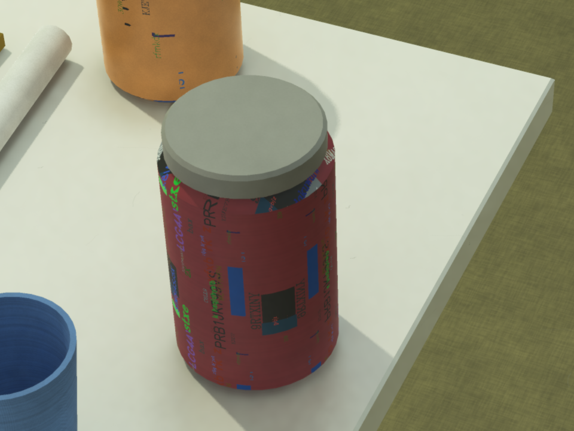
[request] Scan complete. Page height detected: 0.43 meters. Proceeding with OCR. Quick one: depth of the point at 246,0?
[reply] 2.347 meters.
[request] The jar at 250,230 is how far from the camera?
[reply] 0.856 meters.
